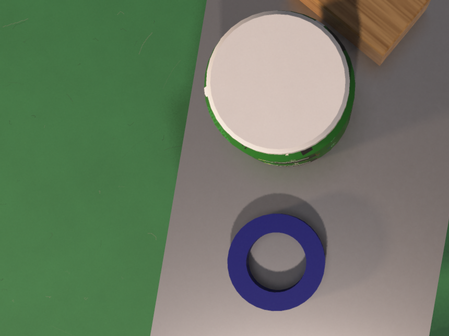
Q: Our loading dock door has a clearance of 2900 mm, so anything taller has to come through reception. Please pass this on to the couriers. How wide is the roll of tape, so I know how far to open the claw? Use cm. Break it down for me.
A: Depth: about 65.9 cm
Opposite edges: (227, 262), (325, 262)
Apparent size = 325 - 227 = 98 px
Focal length: about 1240 px
True size = depth * apparent size / focal length = 65.9 * 98 / 1240 = 5.2 cm
